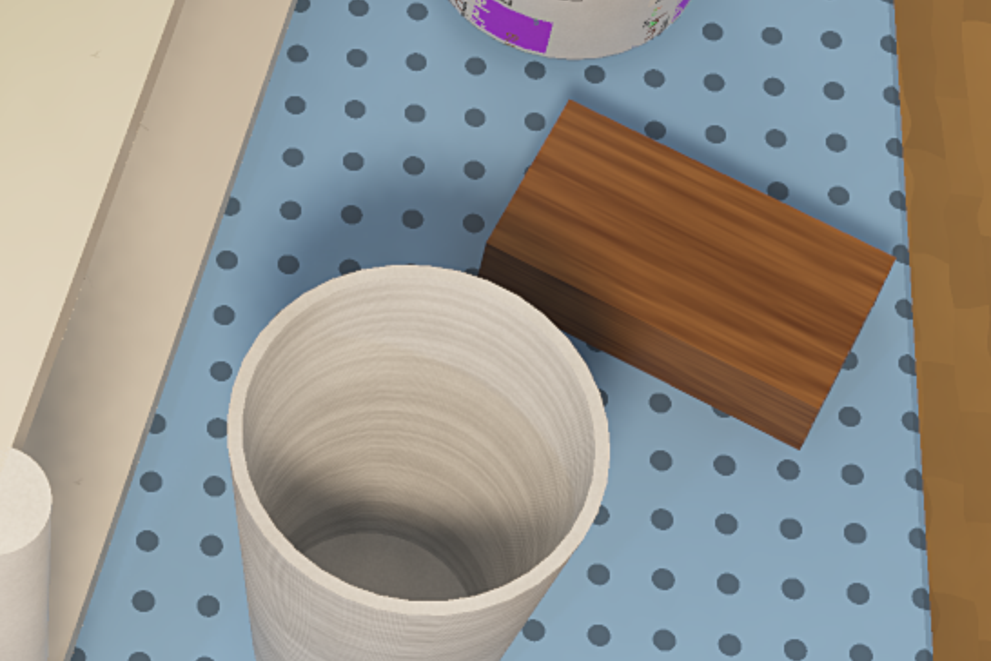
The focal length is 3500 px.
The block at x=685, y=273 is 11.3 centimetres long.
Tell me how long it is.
11.3 centimetres
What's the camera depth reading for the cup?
104.2 centimetres
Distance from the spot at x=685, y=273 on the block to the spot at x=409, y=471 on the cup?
11.8 centimetres
